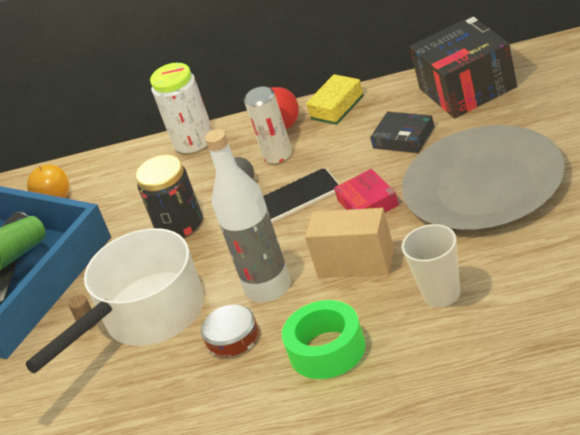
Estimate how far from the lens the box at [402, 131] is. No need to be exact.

2.5 metres

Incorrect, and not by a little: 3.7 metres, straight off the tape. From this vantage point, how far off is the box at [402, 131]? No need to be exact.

3.7 metres

